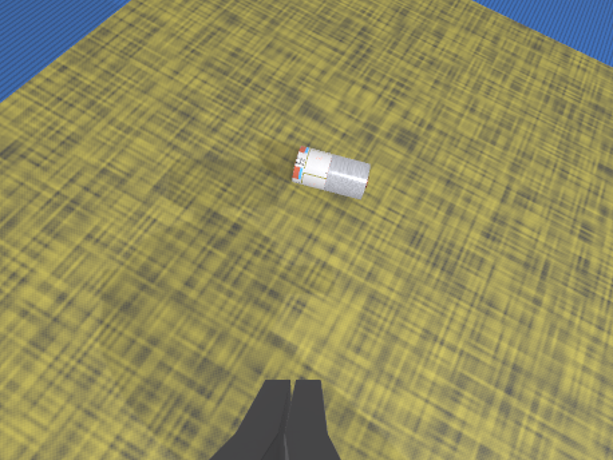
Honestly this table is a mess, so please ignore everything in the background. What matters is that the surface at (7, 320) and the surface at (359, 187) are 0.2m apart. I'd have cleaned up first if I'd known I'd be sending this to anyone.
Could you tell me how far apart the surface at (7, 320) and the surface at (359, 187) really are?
The Euclidean distance from the surface at (7, 320) to the surface at (359, 187) measures 0.2m.
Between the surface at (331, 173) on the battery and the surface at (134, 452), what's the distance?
In the real scene, the surface at (331, 173) on the battery and the surface at (134, 452) are separated by 0.176m, point to point.
